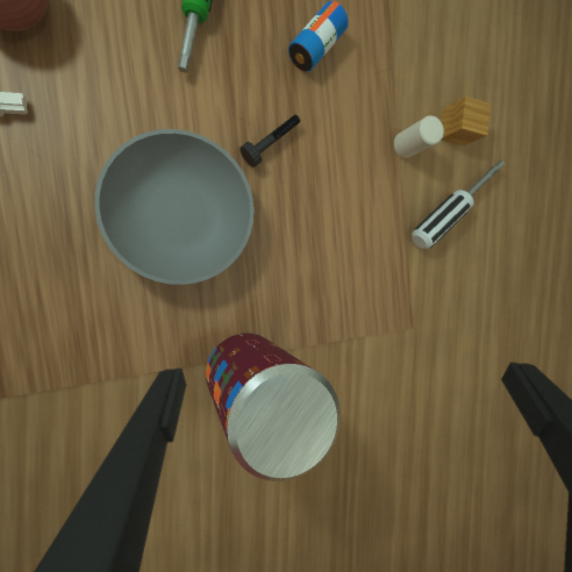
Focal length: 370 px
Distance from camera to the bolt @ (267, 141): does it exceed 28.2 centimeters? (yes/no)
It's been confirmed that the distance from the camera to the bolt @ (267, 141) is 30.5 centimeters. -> yes
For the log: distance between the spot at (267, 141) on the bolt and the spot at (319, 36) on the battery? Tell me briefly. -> Straight line: 9.2 centimeters.
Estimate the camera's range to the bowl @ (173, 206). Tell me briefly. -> 29.3 centimeters from the camera.
